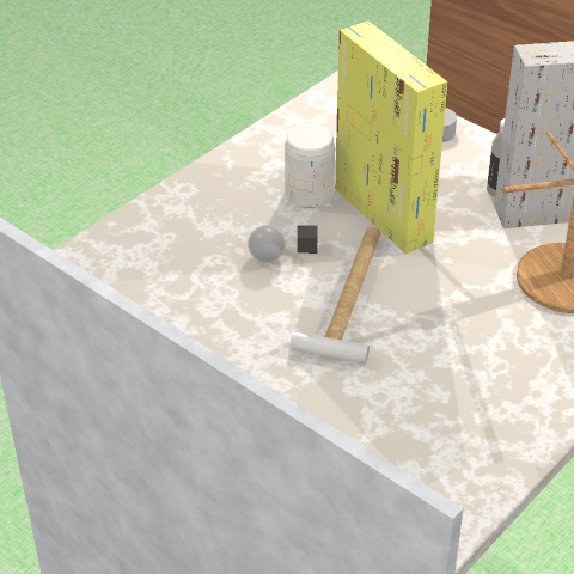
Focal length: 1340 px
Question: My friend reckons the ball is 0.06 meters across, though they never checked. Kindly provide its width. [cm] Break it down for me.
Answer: Depth: about 202.5 cm
Edges: (248, 243), (284, 243)
Size in the image = 284 - 248 = 36 px
Actual size = depth * size in the image / focal length = 202.5 * 36 / 1340 = 5.4 cm
